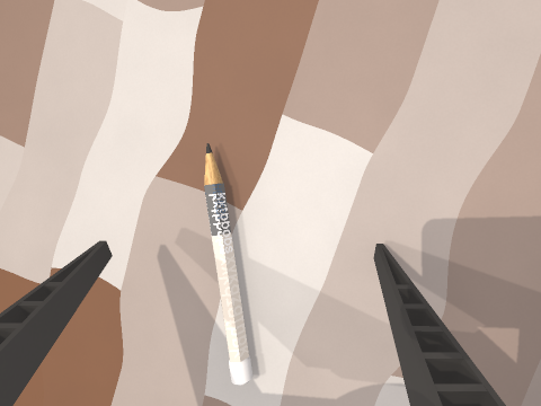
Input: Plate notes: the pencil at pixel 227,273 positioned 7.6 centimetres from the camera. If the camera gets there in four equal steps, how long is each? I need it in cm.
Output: 1.9 centimetres
